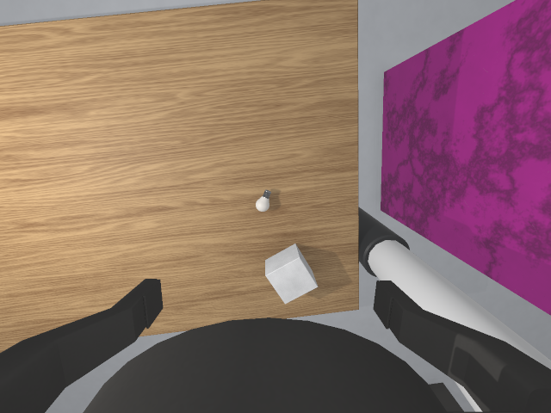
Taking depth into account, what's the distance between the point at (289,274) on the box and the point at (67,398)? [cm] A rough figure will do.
177
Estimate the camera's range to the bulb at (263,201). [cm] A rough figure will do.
39
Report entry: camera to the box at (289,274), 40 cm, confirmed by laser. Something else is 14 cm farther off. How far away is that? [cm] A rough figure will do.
54
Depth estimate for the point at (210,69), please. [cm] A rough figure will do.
36
